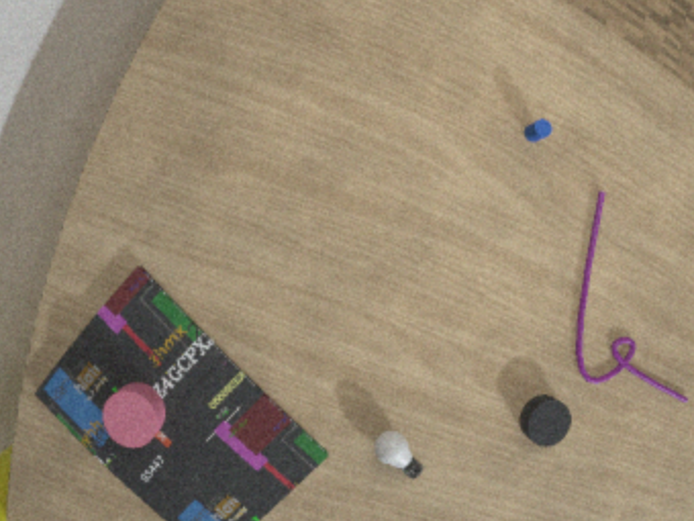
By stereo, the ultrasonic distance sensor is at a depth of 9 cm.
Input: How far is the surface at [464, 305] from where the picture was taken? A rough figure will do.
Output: around 45 cm
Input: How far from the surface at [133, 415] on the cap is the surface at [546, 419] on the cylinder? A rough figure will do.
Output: around 37 cm
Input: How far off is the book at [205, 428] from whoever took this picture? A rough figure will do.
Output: around 42 cm
